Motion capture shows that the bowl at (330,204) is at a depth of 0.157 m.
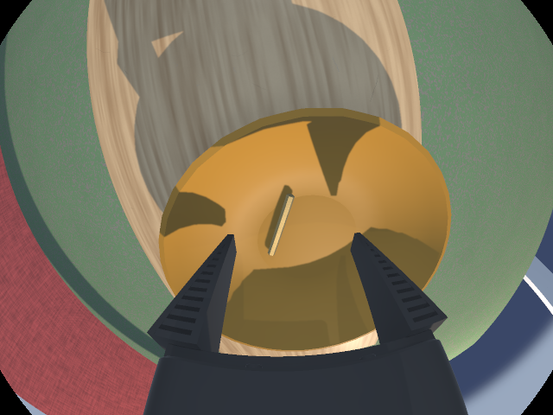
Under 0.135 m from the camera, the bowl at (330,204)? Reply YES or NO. NO
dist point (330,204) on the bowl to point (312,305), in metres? about 0.113 m
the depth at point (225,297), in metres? about 0.107 m
